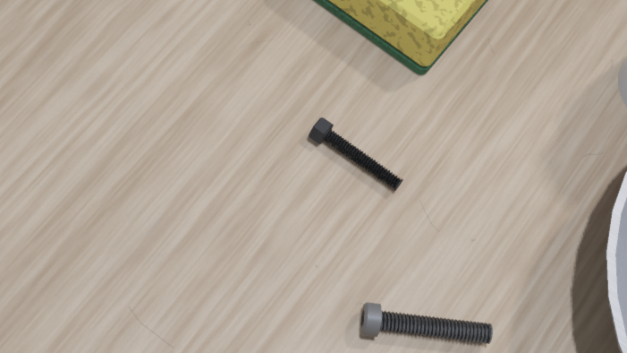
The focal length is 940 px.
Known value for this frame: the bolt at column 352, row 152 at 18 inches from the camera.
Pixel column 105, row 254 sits 16.9 inches from the camera.
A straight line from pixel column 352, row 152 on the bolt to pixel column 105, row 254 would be 5 inches long.
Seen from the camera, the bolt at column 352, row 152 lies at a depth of 18 inches.
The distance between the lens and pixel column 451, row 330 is 16.6 inches.
